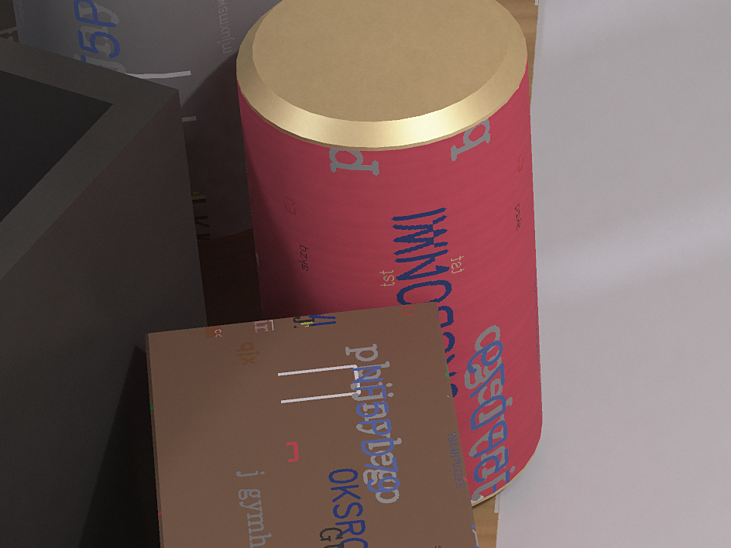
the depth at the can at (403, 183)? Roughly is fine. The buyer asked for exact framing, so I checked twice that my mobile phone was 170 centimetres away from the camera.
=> 76 centimetres
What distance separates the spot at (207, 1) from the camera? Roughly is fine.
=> 82 centimetres
